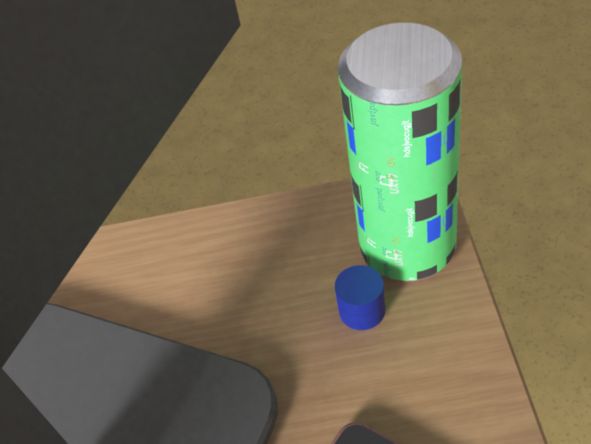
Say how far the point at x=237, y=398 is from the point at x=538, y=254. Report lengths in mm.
1245mm
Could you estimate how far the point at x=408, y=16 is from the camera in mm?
2056mm
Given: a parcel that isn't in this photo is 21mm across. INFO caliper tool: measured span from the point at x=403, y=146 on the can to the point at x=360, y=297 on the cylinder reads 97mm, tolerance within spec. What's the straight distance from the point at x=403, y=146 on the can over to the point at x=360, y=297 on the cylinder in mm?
97mm
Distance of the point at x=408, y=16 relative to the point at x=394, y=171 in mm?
1983mm
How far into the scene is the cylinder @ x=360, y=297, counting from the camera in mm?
421mm
